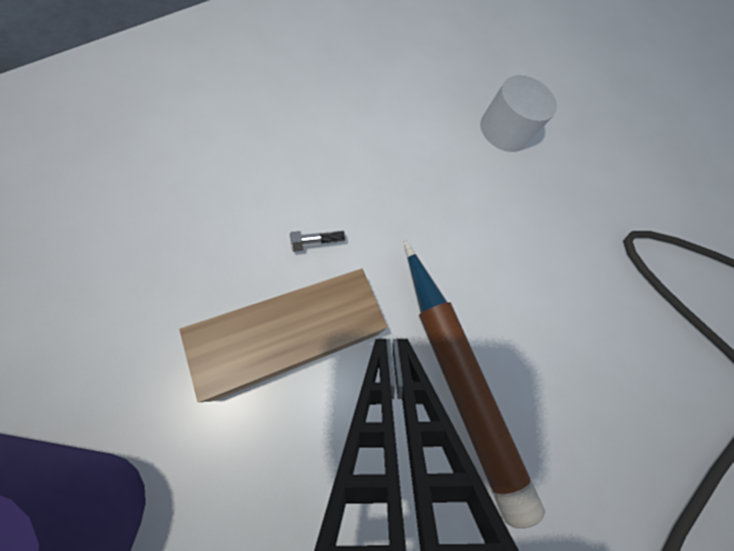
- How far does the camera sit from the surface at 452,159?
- 7.7 inches.
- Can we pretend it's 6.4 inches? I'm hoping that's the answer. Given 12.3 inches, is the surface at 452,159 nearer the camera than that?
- Yes.
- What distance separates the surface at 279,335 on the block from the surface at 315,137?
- 4.6 inches.
